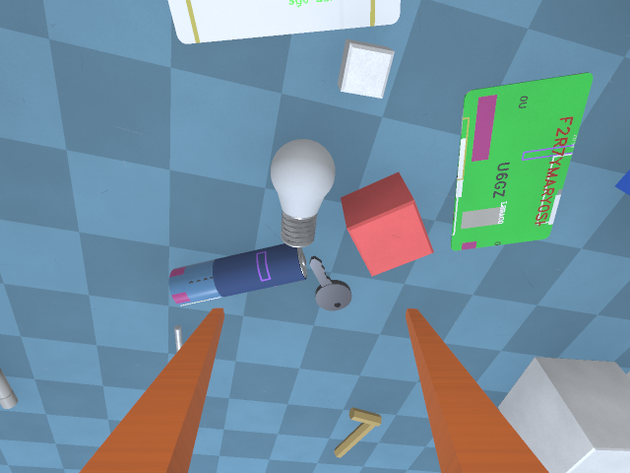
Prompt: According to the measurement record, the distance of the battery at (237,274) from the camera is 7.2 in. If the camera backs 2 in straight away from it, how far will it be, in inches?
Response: 9.2 in

